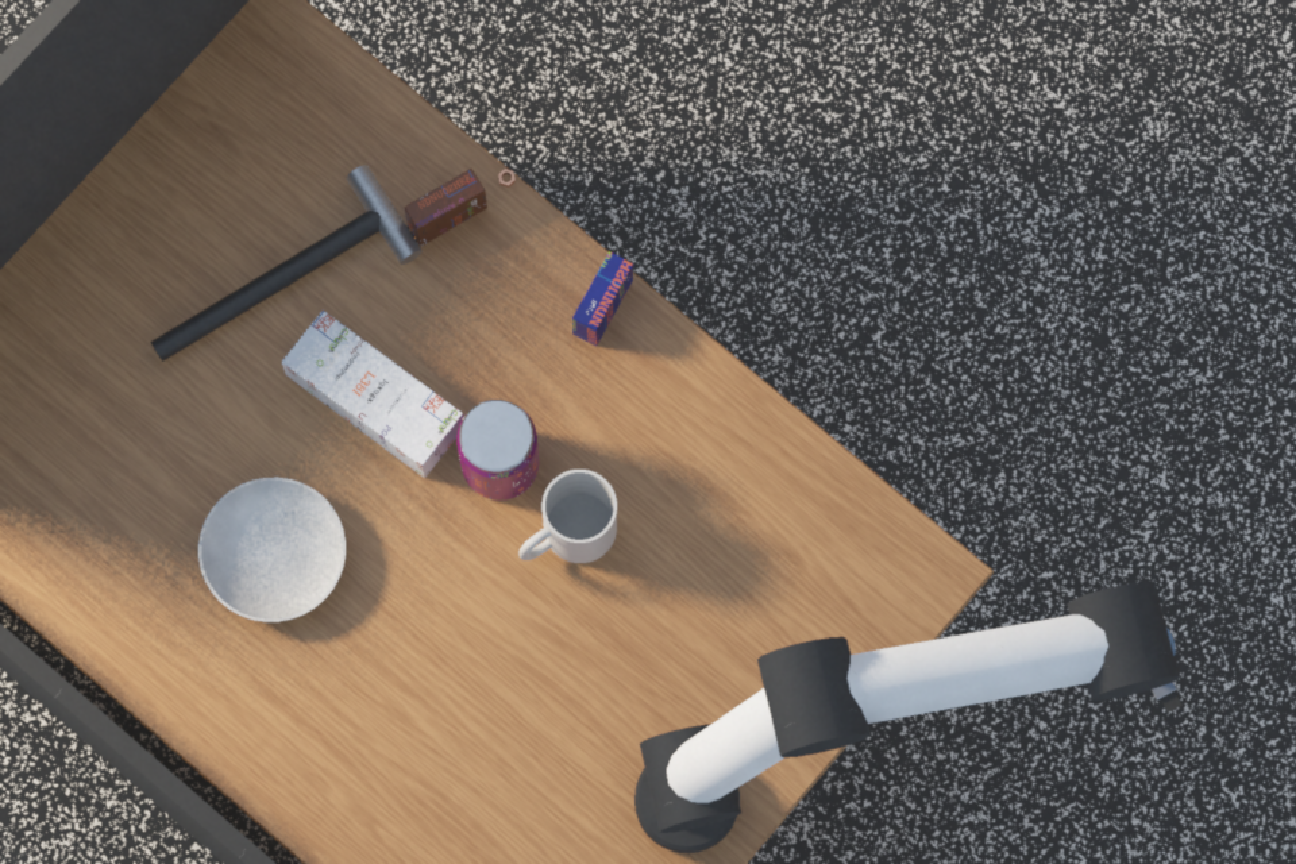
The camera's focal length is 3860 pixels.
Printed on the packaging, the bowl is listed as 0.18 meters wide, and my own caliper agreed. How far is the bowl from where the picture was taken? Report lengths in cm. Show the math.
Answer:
Actual span = 18.0 cm (as stated)
Edges: (199, 550), (344, 550)
Apparent span = 344 - 199 = 145 px
Distance from the camera = focal length × actual span / apparent span = 3860 × 18.0 / 145 = 479.2 cm
